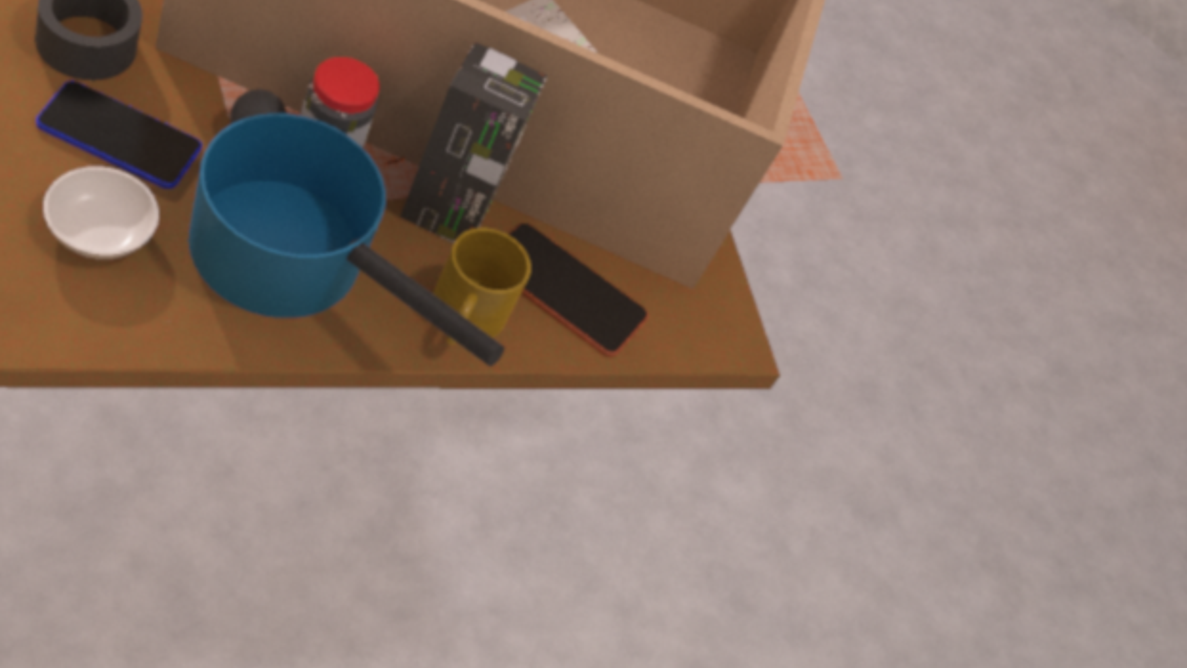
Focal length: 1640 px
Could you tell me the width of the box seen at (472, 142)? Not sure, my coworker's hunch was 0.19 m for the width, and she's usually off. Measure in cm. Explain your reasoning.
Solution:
Distance from the camera ≈ 152.1 cm
Endpoints: (434, 129), (508, 161)
Size in pixels = √((508 - 434)² + (161 - 129)²) = 81 px
True size = distance from the camera · size in pixels / focal length = 152.1 · 81 / 1640 = 7.5 cm
